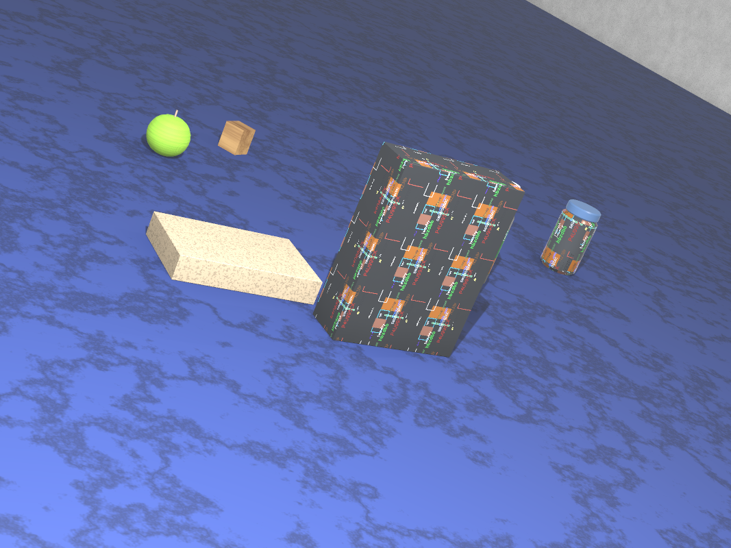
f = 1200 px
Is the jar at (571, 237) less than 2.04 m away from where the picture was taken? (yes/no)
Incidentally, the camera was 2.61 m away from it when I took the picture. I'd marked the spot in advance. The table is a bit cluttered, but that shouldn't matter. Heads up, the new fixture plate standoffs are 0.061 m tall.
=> no
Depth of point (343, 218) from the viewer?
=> 2.4 m
